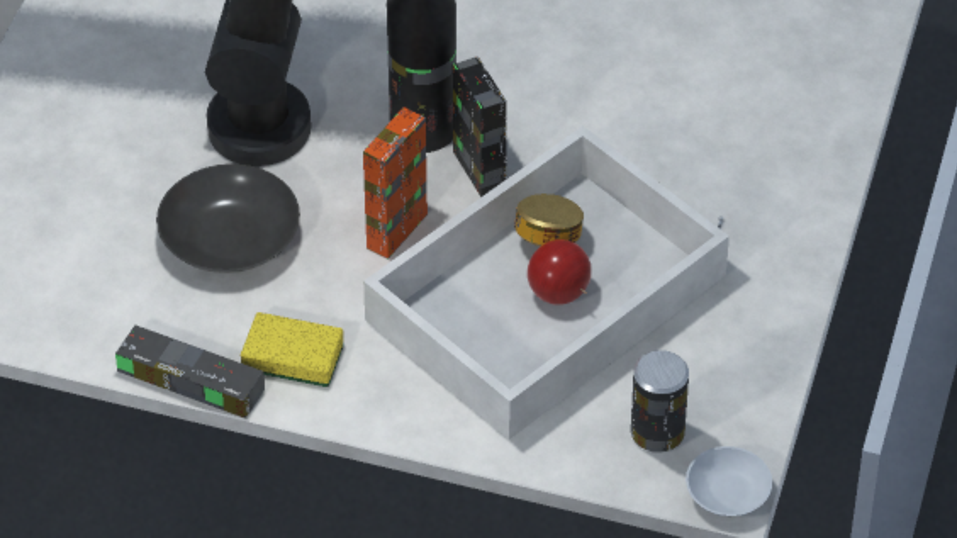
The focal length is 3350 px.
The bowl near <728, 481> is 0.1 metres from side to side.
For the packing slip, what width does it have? 0.1 metres
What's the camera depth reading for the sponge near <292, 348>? 4.05 metres
